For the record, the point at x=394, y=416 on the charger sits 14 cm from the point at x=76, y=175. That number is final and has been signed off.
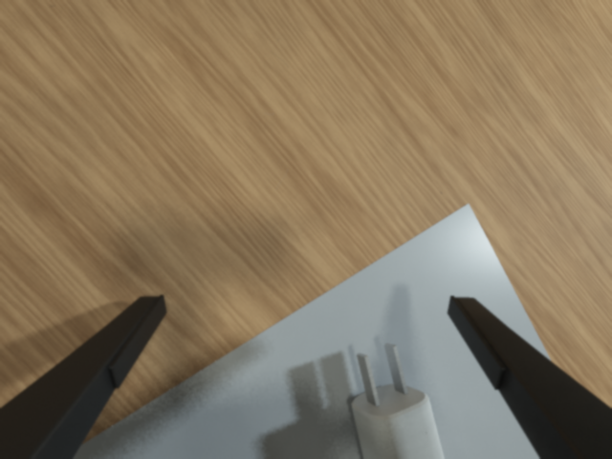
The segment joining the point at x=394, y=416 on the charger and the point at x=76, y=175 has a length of 14 cm.
